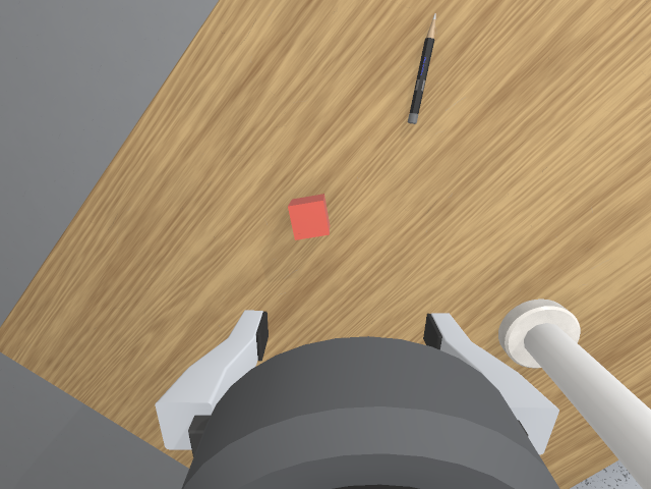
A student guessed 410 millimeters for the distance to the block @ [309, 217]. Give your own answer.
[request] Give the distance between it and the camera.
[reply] 345 millimeters
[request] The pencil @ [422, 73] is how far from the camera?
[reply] 324 millimeters
